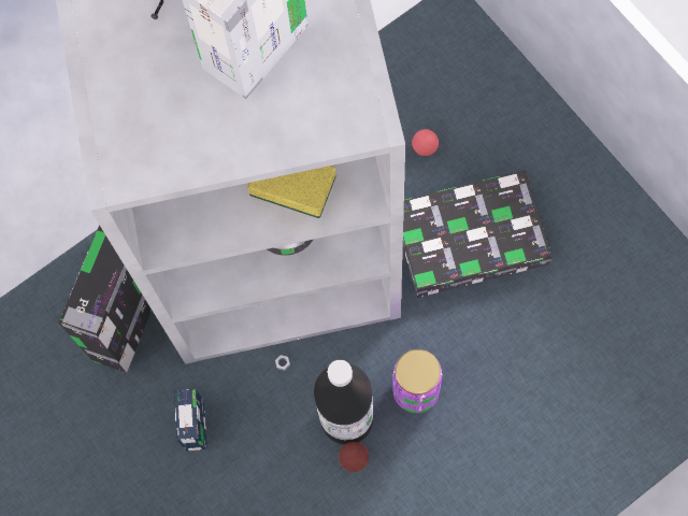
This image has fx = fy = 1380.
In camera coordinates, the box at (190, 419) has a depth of 1.9 m.
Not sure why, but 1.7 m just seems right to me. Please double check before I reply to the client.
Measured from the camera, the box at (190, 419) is 1.9 m away.
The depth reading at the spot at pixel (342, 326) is 2 m.
